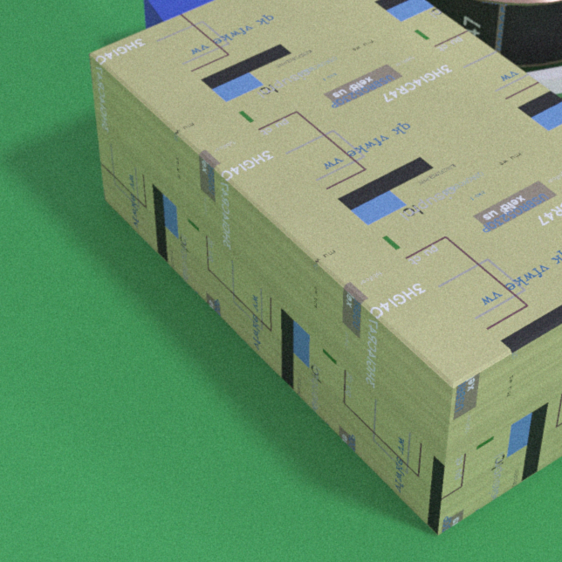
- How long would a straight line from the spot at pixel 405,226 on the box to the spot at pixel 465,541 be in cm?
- 8.4 centimetres
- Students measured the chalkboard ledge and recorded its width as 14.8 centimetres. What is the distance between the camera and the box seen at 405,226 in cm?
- 42.6 centimetres
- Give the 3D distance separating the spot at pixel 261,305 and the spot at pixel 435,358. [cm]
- 7.9 centimetres
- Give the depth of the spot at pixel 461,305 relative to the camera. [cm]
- 40.6 centimetres
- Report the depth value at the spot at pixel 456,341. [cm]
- 39.7 centimetres
